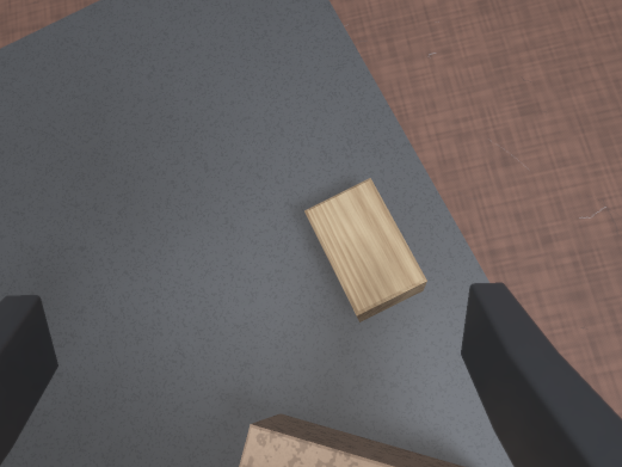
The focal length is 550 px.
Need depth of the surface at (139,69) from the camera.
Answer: It's roughly 0.291 meters from the lens.
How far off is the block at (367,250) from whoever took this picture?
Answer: Depth: 0.221 meters.
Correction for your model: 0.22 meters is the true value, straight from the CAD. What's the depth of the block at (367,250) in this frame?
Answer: That's 0.22 meters.
